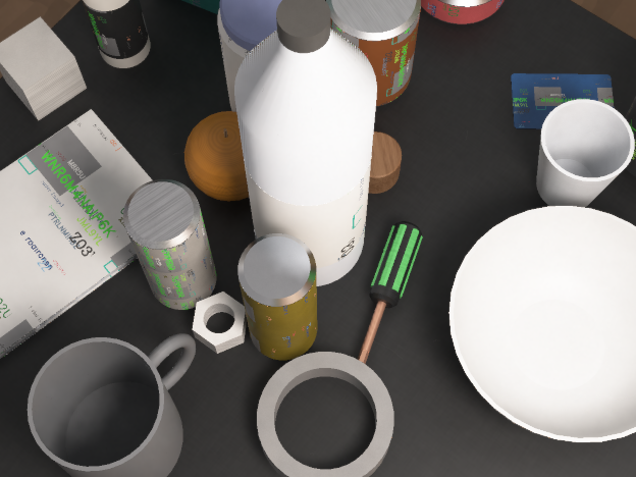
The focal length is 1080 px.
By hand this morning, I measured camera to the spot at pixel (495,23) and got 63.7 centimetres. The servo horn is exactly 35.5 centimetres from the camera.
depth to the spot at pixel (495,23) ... 63.7 centimetres.
